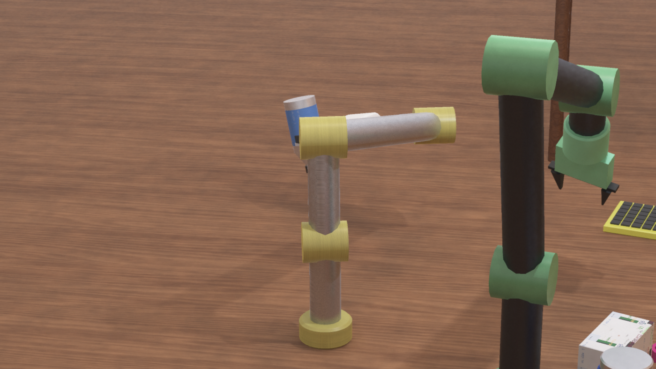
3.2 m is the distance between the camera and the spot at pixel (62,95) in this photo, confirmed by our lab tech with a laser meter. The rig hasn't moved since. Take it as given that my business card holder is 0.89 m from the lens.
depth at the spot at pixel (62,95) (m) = 3.2
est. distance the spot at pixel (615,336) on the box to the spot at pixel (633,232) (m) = 0.5
